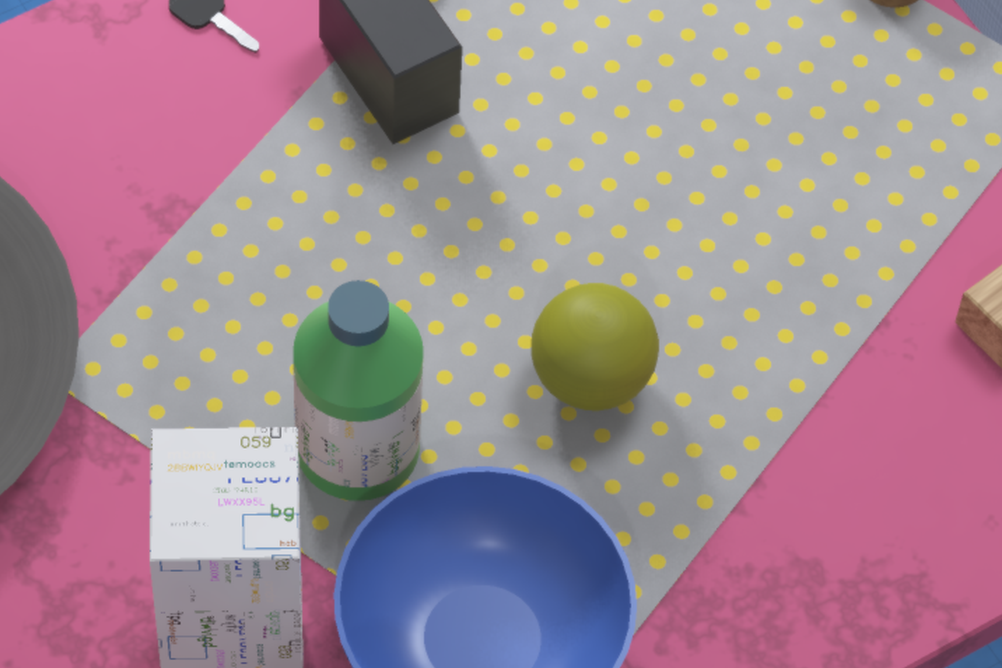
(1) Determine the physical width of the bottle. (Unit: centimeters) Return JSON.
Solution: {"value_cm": 6}
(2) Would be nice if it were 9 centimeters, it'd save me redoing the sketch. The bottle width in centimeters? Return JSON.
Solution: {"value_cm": 6}
